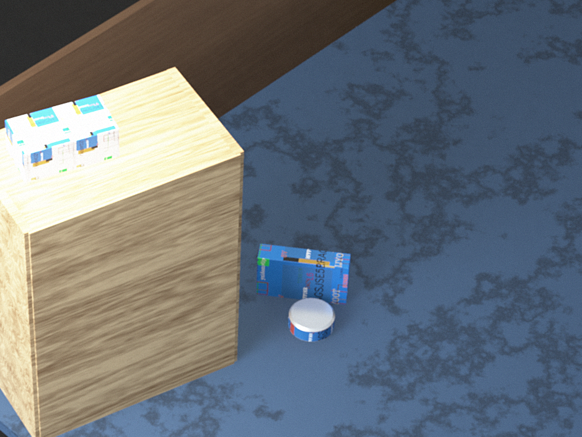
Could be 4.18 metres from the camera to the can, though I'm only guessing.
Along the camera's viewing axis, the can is 4.42 metres out.
